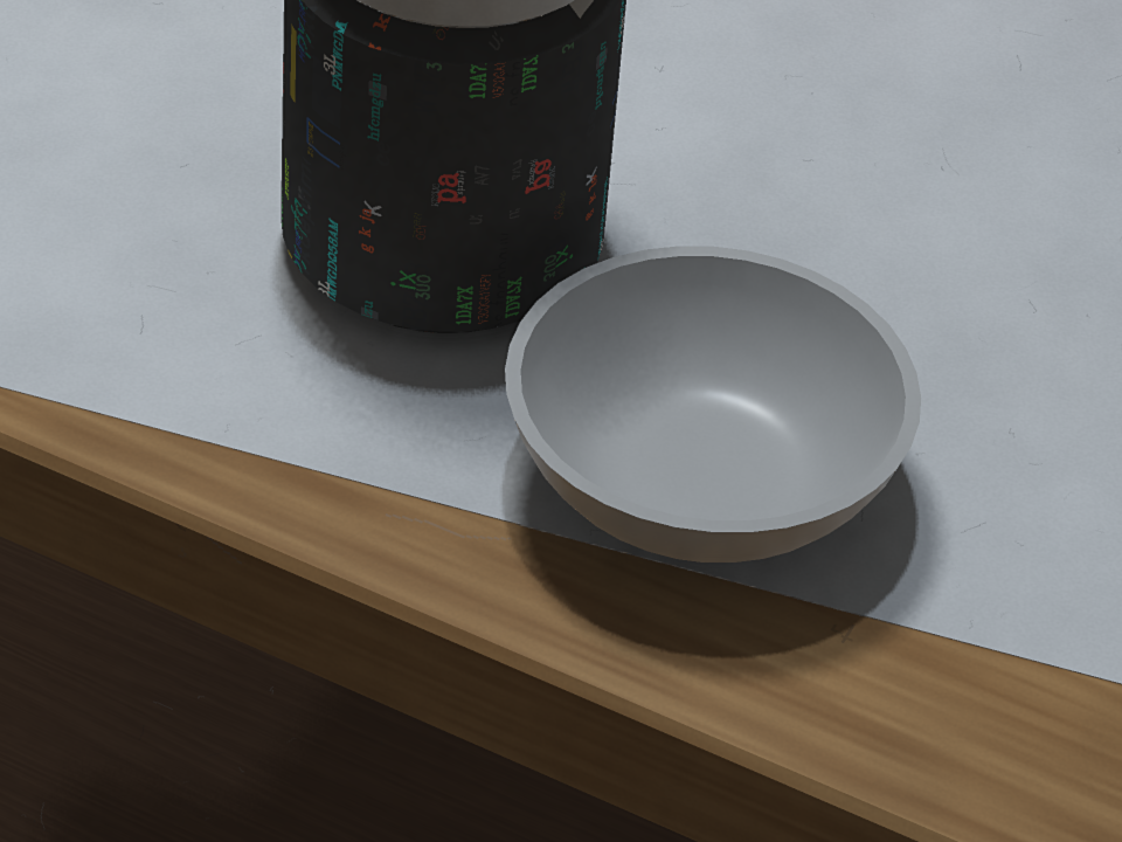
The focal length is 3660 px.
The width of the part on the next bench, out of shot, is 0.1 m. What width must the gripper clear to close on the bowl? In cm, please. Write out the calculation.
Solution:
Depth ≈ 69.6 cm
Edge pixels: (510, 404), (920, 404)
Size in the image = 920 − 510 = 410 px
Physical size = depth × size in the image ÷ focal length = 69.6 × 410 ÷ 3660 = 7.8 cm
